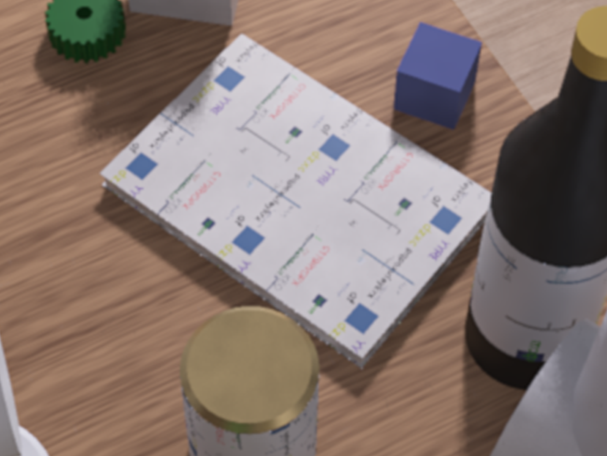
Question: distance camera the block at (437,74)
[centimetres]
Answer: 103 cm.

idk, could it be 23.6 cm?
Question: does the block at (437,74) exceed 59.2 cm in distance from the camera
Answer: Yes.

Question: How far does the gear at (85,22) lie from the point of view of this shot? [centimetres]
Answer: 107.6 cm.

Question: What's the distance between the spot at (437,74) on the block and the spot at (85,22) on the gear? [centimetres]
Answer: 24.1 cm.

